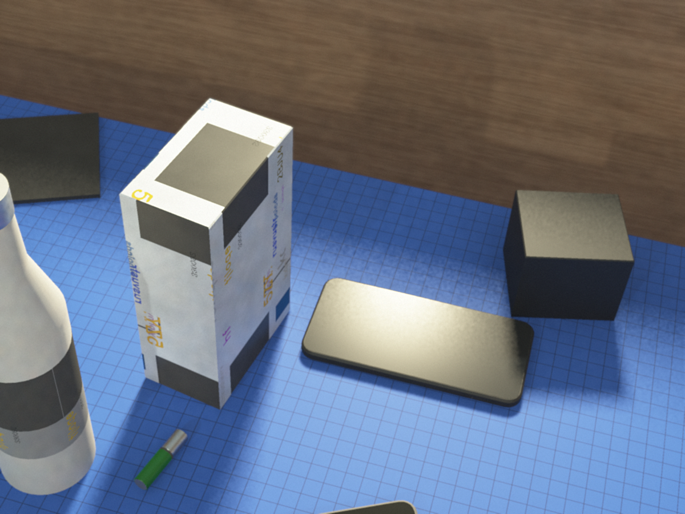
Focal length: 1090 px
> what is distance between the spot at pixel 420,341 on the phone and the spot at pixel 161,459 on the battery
approx. 0.199 metres
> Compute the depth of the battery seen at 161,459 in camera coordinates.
approx. 0.686 metres
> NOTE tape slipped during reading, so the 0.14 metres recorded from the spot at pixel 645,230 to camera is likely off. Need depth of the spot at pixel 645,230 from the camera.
approx. 1.089 metres
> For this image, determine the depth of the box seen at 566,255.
approx. 0.751 metres
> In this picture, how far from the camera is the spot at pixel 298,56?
approx. 1.056 metres
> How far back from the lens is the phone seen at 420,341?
approx. 0.765 metres
